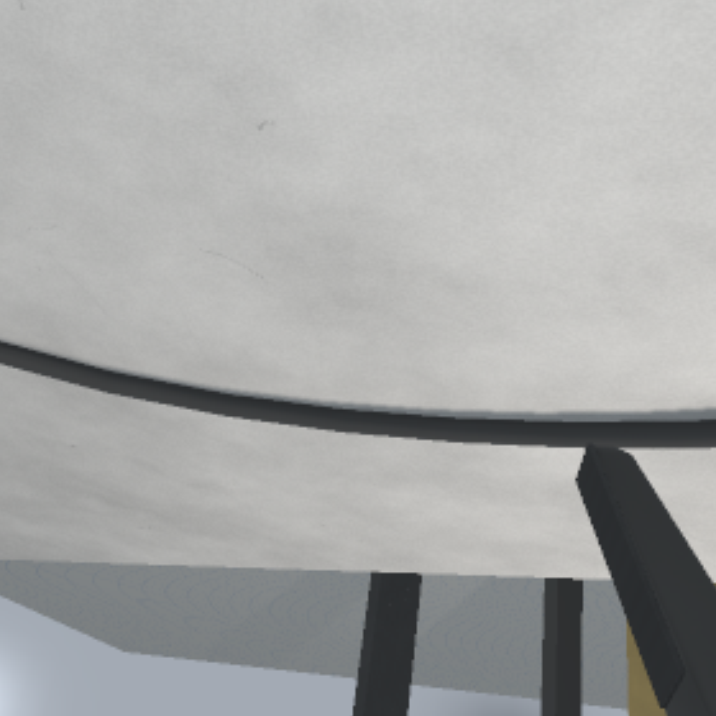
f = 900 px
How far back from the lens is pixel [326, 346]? 0.229 m from the camera.
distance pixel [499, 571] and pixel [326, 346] It's about 0.167 m.
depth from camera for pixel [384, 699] About 2.711 m.
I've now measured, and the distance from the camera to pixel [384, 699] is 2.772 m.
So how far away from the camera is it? Using the given value, 2.772 m.
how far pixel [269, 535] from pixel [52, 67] It comes to 0.263 m.
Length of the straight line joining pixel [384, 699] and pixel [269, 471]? 2.62 m
